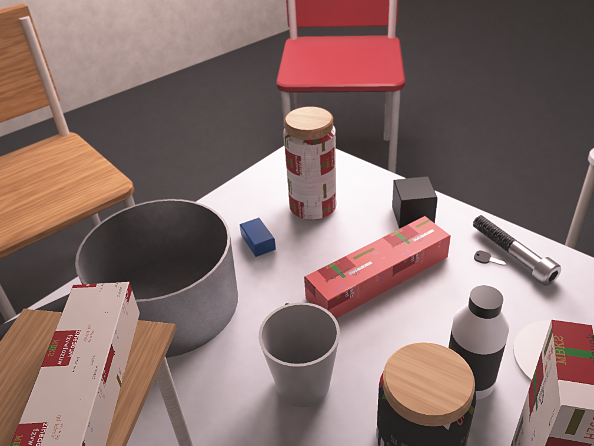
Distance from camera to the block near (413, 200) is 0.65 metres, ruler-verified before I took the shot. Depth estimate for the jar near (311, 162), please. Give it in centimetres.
63.9 centimeters.
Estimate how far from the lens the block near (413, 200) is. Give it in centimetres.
65 centimeters.
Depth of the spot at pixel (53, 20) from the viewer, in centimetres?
222.7 centimeters.
